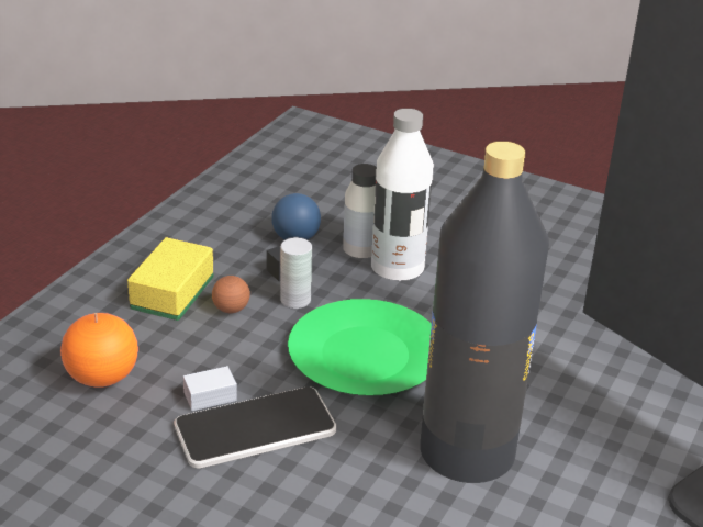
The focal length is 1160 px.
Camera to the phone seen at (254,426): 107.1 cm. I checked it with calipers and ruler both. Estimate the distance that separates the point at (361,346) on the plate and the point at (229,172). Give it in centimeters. Approximately 39 cm
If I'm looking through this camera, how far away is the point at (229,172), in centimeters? Approximately 147.4 cm
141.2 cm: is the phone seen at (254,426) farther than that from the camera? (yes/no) No
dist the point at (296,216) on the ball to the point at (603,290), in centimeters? Approximately 37.6 cm
